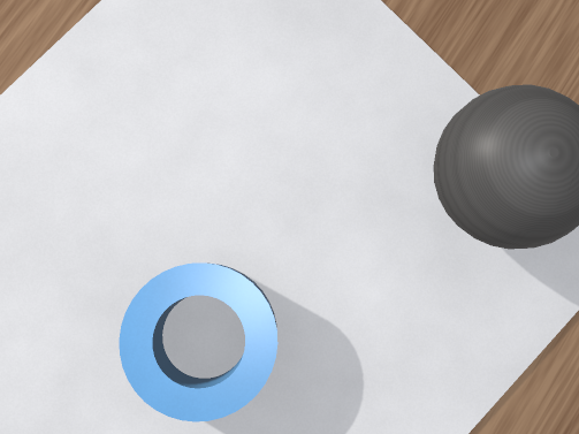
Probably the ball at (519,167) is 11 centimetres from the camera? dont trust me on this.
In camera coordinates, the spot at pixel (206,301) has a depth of 22.9 centimetres.
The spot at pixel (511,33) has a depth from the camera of 24.3 centimetres.
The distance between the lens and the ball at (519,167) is 18.1 centimetres.
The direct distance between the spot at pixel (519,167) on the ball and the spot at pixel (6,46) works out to 19.5 centimetres.
